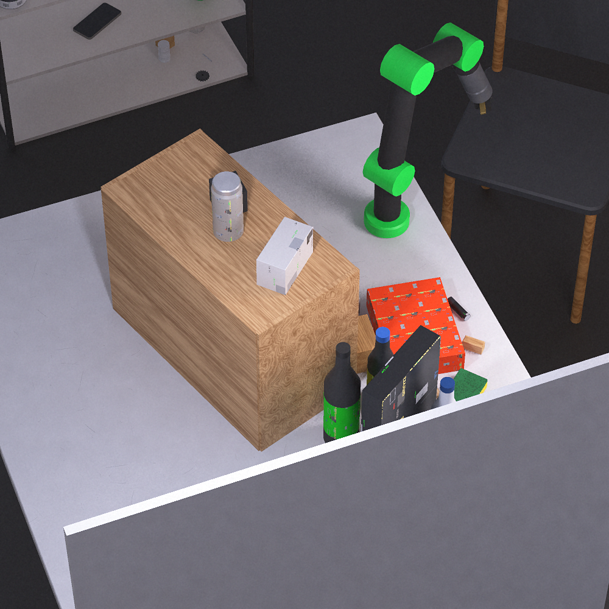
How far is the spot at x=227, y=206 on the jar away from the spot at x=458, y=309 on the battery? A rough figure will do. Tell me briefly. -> Approximately 2 feet.
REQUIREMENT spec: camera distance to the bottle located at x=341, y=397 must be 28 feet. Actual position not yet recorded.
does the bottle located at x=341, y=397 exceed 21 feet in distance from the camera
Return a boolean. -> False
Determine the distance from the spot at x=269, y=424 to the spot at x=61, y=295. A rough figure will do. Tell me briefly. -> Somewhere around 2 feet.
